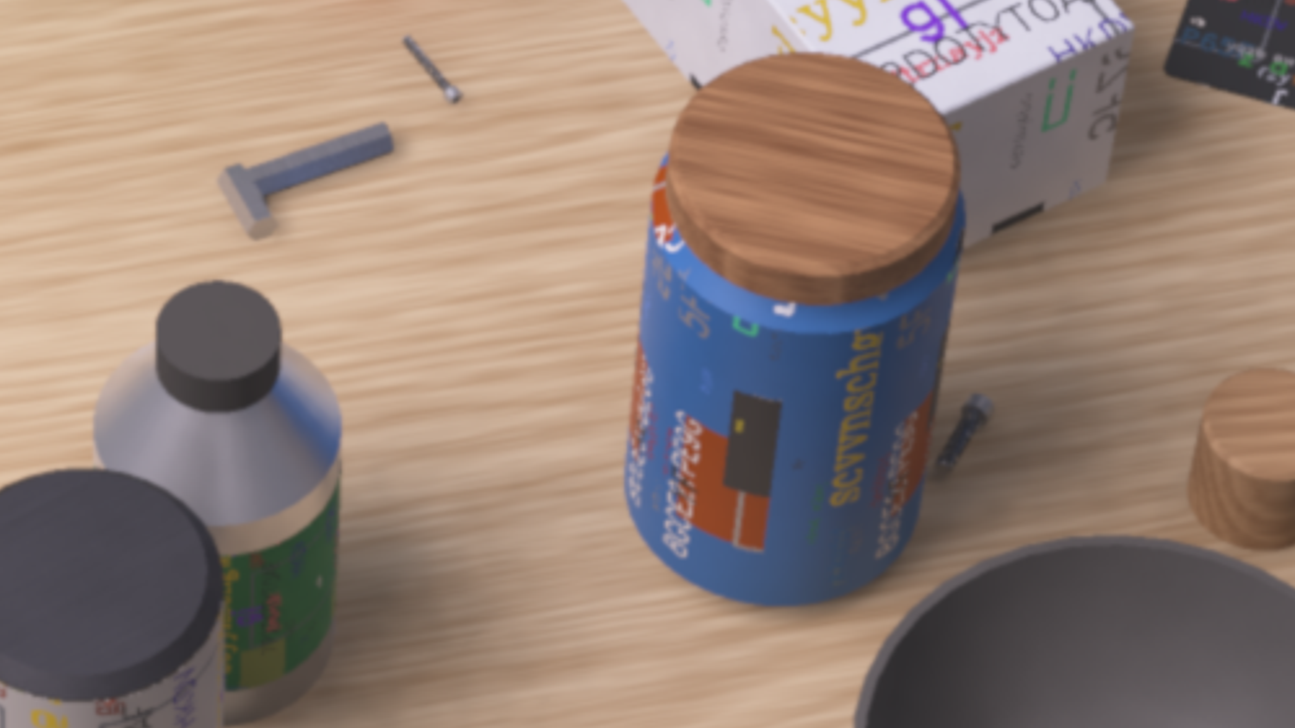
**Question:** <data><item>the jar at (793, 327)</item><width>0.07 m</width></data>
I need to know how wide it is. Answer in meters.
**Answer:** 0.07 m

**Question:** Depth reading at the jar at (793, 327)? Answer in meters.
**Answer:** 1.4 m

